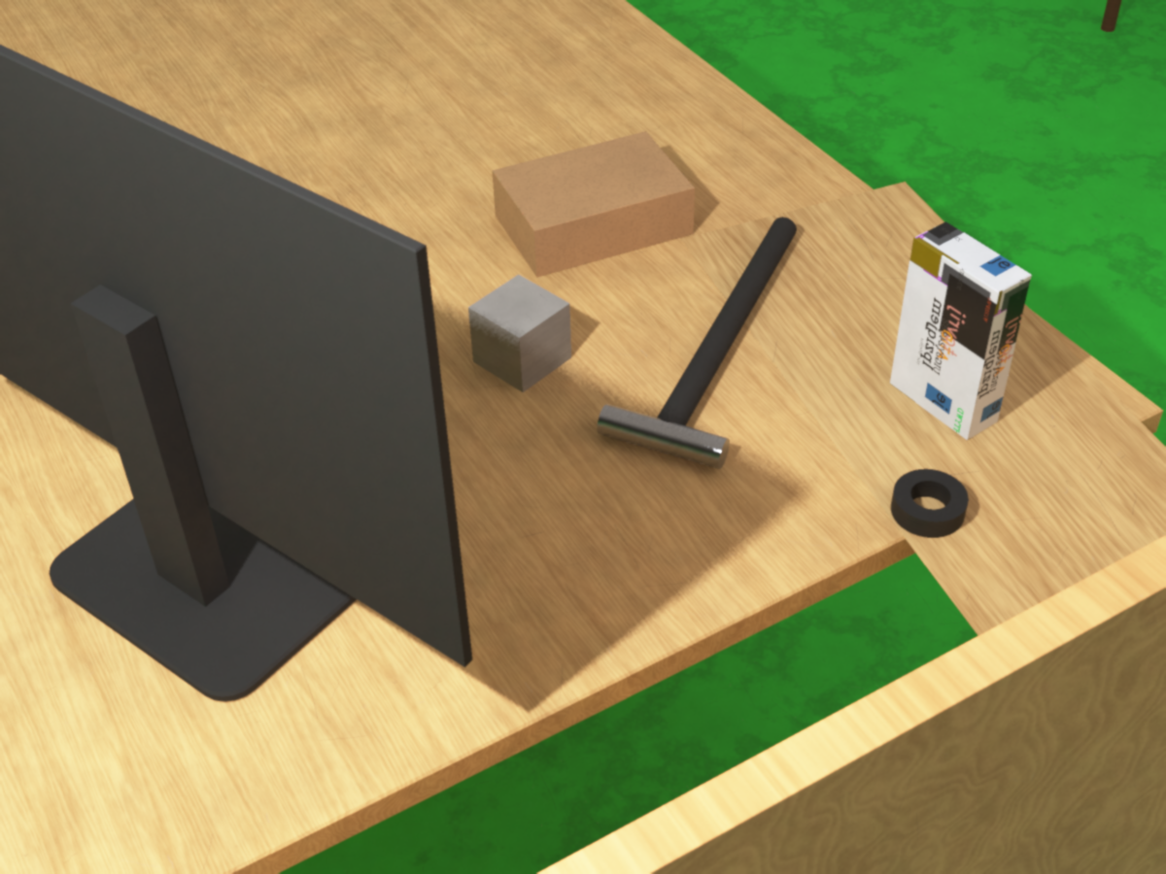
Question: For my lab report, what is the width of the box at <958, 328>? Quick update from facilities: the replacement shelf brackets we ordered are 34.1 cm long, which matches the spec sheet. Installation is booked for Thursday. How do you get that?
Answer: Depth: about 125.5 cm
Edge pixels: (901, 317), (1014, 344)
Size in pixels = sqrt((1014 - 901)^2 + (344 - 317)^2) = 116 px
Focal length: about 1510 px
Actual size = depth * size in pixels / focal length = 125.5 * 116 / 1510 = 9.6 cm
